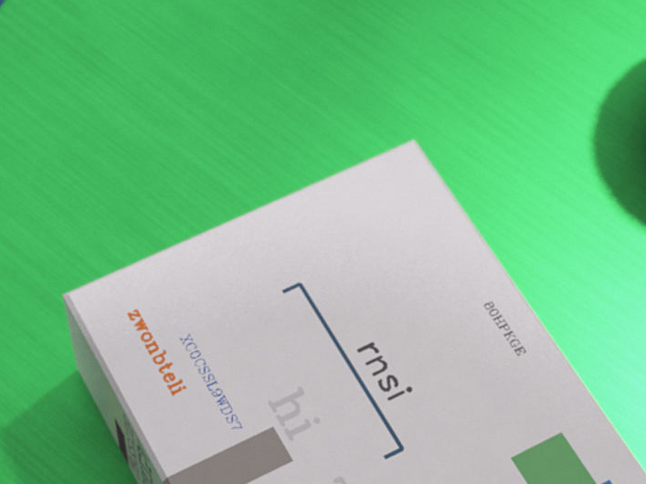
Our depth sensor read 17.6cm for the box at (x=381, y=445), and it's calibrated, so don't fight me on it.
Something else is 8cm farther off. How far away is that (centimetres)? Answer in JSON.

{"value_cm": 25.6}

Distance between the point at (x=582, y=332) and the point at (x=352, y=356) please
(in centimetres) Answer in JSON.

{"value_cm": 3.9}

